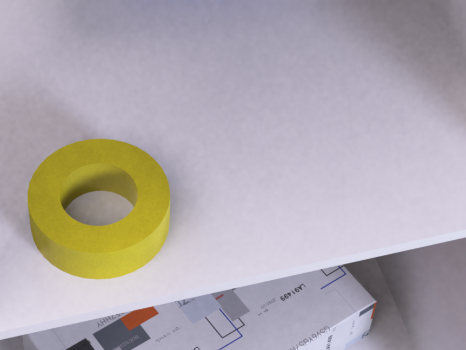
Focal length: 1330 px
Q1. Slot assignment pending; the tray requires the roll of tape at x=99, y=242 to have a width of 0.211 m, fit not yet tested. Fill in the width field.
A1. Around 0.057 m, I'd say.

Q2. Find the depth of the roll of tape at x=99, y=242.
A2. About 0.529 m from the camera.

